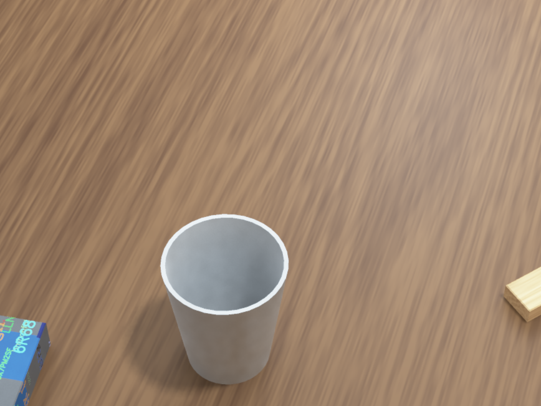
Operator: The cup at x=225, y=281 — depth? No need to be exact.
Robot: 101 cm
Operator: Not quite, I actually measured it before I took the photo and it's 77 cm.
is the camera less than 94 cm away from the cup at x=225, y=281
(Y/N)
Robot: Y
